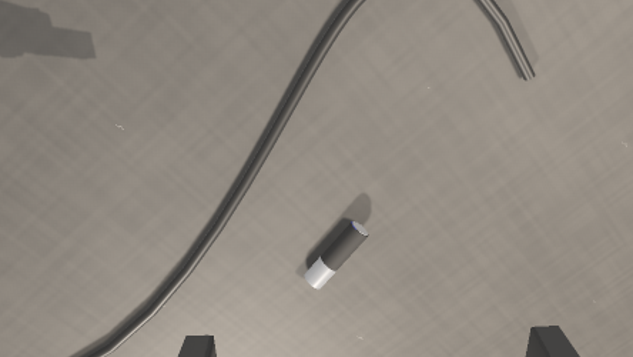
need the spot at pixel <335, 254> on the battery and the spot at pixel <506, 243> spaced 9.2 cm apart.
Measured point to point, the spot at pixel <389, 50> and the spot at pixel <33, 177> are 22 cm apart.
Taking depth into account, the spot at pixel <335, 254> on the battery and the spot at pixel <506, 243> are 12.4 cm apart.
